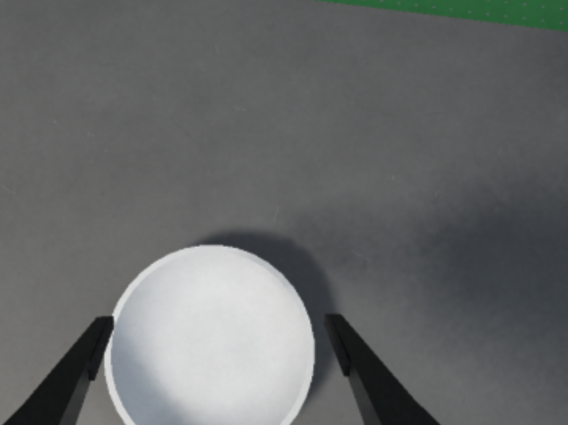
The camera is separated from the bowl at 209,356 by 23.8 cm.
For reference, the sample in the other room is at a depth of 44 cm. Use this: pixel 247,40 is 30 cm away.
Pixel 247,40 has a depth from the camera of 30 cm.
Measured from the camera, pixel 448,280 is 25.7 cm away.
